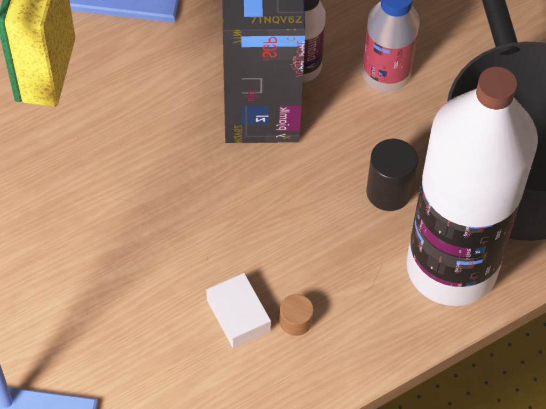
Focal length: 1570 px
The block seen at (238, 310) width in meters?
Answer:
Around 0.04 metres
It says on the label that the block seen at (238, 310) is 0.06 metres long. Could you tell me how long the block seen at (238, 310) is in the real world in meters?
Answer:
0.06 metres
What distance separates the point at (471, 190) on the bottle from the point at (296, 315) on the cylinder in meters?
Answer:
Around 0.23 metres
